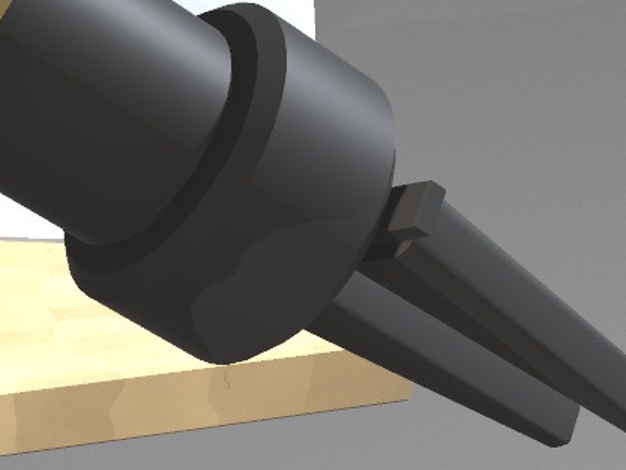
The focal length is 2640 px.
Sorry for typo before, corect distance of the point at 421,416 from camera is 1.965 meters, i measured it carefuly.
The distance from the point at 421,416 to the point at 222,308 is 1.352 meters.
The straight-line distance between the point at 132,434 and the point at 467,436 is 1.067 meters.
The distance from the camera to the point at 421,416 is 1.965 meters.
